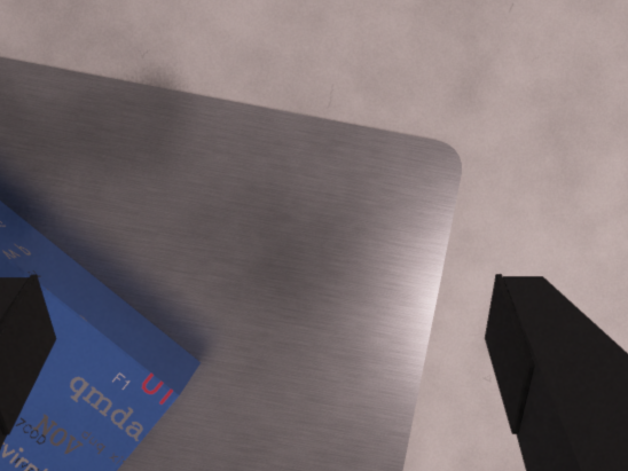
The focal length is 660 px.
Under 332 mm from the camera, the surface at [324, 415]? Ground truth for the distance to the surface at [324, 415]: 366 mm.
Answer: No.
